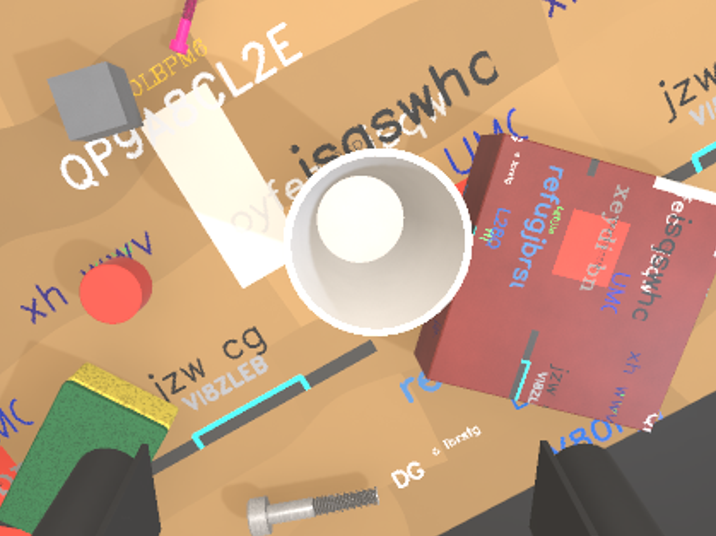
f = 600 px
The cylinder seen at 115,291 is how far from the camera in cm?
32 cm
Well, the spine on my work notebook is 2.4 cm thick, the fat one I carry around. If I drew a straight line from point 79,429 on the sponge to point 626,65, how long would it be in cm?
36.1 cm
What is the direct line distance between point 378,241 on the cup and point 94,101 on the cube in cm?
16.4 cm
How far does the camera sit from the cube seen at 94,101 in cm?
29.6 cm
